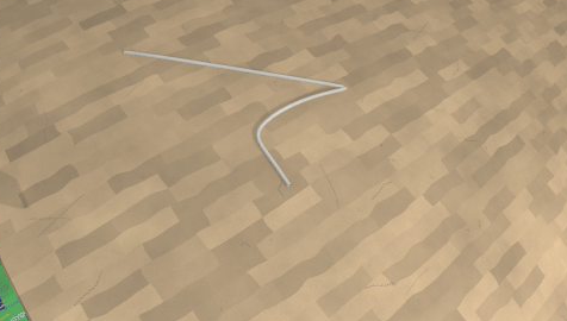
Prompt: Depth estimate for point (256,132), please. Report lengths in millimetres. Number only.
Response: 340

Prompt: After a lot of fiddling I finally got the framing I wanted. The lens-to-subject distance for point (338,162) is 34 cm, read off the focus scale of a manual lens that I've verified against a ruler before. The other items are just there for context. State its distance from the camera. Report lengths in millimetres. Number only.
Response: 340

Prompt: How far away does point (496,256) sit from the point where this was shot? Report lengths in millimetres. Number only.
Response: 328

